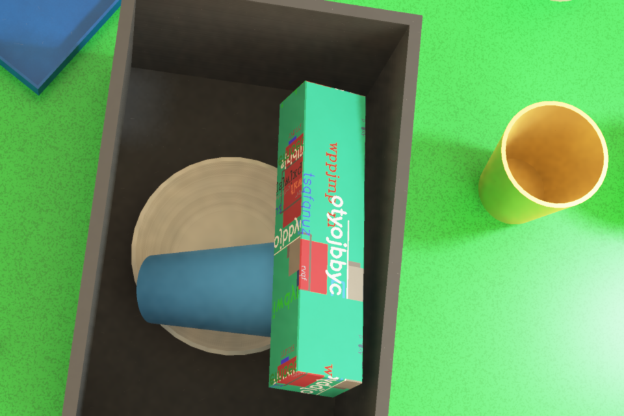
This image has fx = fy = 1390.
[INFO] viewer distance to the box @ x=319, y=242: 35 inches
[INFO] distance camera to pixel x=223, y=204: 41.4 inches
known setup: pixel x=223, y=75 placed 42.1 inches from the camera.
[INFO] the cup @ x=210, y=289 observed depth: 37 inches
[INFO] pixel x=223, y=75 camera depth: 42.1 inches
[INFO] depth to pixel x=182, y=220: 41 inches
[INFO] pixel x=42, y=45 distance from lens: 41.9 inches
